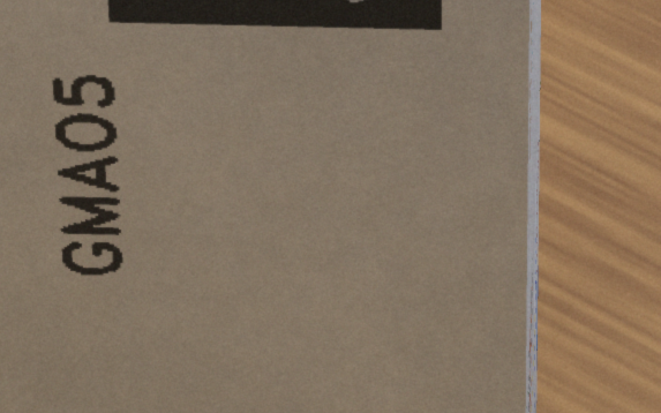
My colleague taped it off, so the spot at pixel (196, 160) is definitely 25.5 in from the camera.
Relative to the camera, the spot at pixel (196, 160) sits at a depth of 25.5 in.
